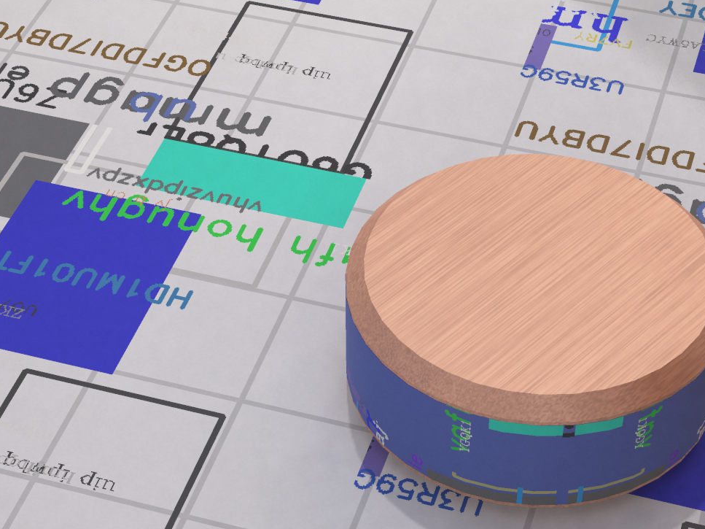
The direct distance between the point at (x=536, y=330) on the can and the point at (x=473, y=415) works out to 1 inch.
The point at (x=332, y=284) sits 18 inches from the camera.
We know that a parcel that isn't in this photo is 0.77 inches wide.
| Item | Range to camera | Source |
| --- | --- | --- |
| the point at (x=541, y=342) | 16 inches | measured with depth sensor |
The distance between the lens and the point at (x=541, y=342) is 16 inches.
